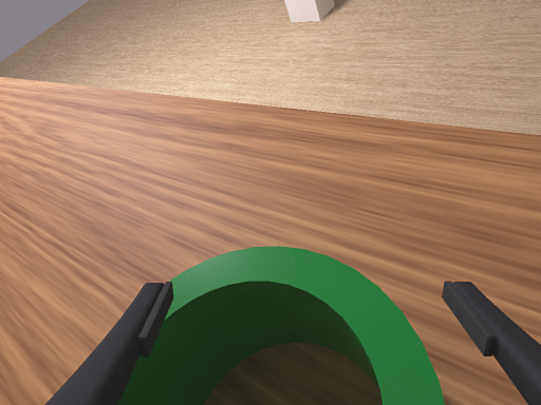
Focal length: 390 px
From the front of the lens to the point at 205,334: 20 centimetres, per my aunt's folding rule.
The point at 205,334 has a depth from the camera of 20 centimetres.
